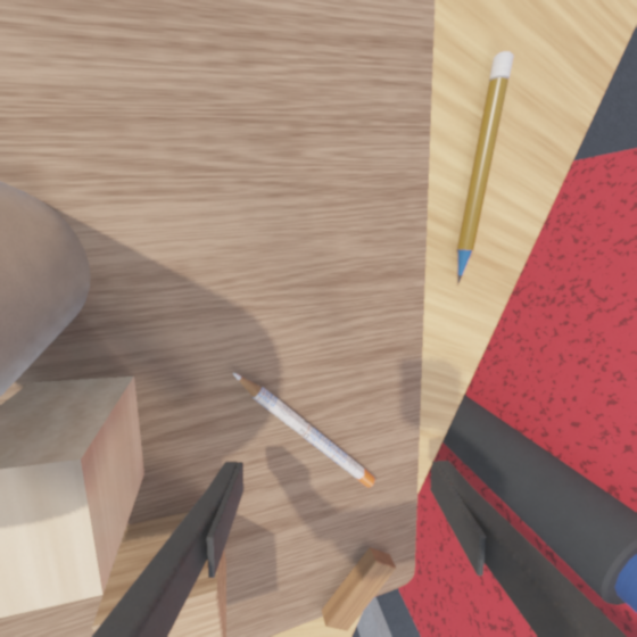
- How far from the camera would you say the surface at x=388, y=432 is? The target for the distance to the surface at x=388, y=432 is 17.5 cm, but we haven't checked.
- around 19.6 cm
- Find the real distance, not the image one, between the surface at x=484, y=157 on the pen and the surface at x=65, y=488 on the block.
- around 21.6 cm
